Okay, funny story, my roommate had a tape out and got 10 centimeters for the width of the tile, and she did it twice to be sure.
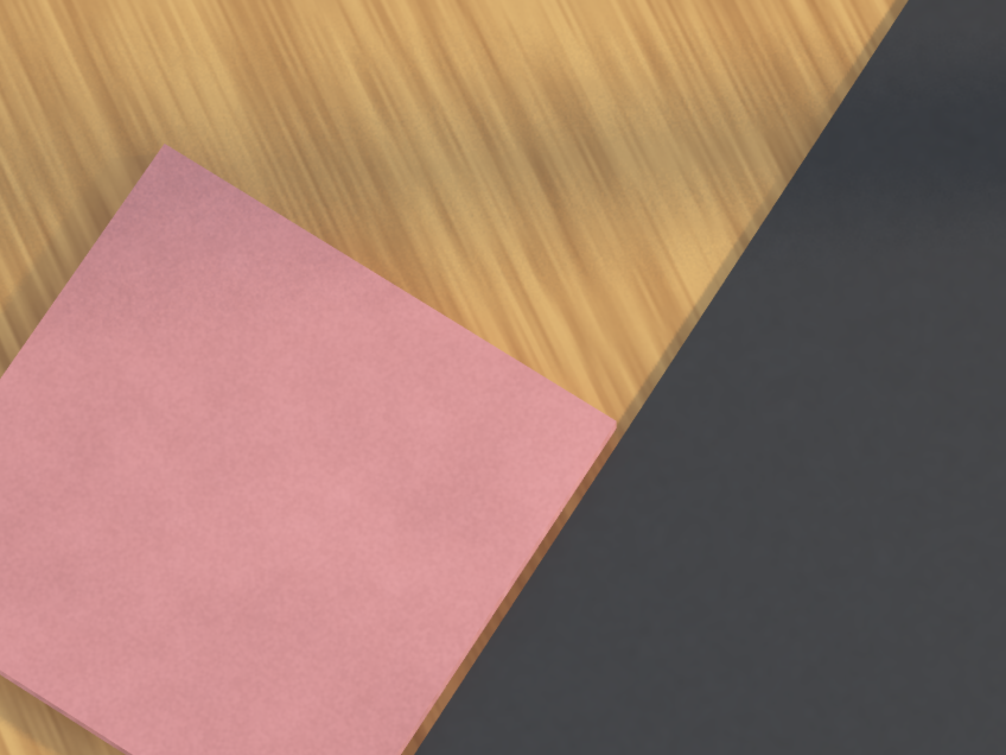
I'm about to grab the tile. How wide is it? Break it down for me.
Real span: about 10.0 cm (from the question)
There's nothing to calculate: the width is 10.0 cm.
